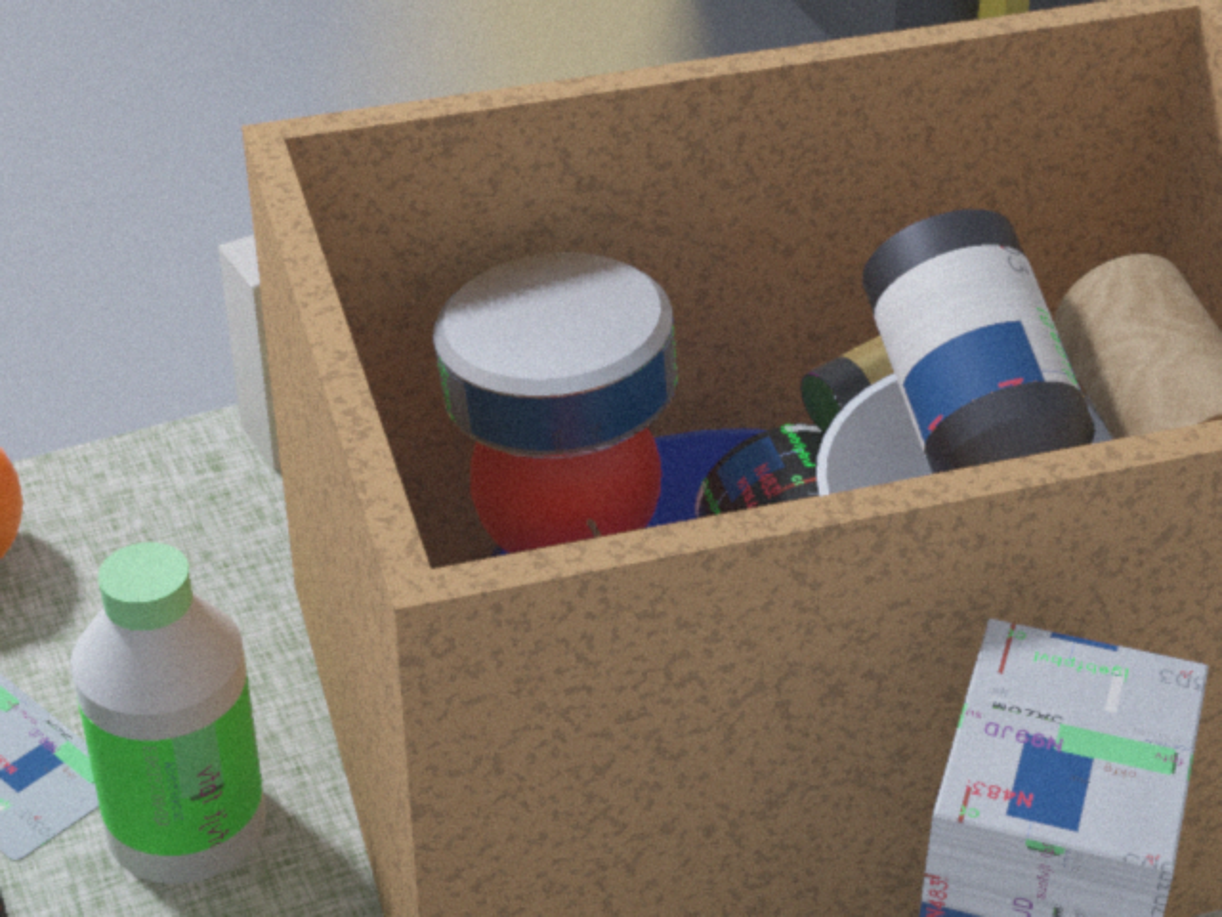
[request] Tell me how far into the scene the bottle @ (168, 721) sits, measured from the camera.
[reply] 30.3 in
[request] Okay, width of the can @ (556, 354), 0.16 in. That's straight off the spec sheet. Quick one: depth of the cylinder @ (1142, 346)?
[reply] 29.3 in
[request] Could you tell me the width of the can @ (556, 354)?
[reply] It looks closer to 3.2 in, so I'd double-check that 0.16 in.
